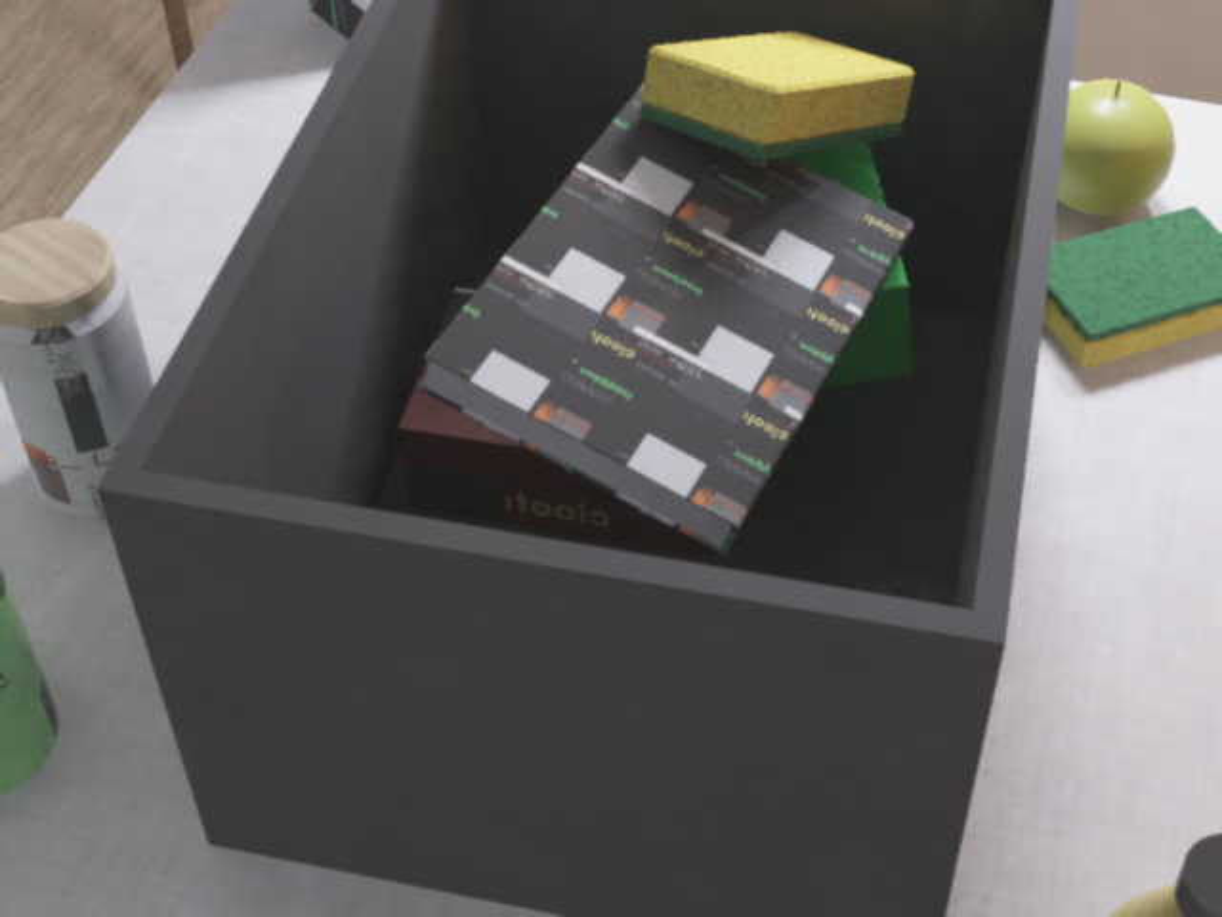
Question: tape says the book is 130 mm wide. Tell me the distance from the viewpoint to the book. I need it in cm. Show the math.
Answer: True span: about 13.0 cm (your figure)
Endpoints: (528, 229), (818, 390)
Span in pixels = sqrt((818 - 528)^2 + (390 - 229)^2) = 332 px
Focal length: about 1900 px
Distance from the camera = focal length * true span / span in pixels = 1900 * 13.0 / 332 = 74.4 cm
